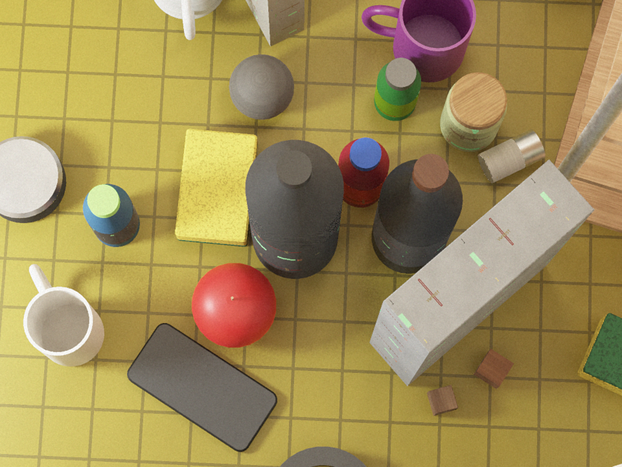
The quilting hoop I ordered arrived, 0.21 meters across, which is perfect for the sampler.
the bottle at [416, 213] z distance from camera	1.48 meters
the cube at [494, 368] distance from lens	1.65 meters
